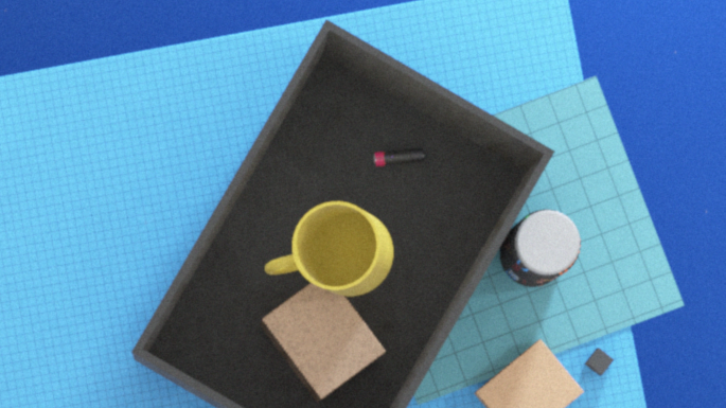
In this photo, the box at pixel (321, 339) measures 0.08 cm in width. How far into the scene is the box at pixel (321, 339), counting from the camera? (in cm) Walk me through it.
0.08 cm can't be right, so I'll go by the picture.
Actual size: about 8.5 cm
Opposite edges: (287, 362), (355, 312)
Size in pixels = sqrt((355 - 287)^2 + (362 - 312)^2) = 84 px
Focal length: about 3240 px
Distance = focal length * actual size / size in pixels = 3240 * 8.5 / 84 = 327.9 cm
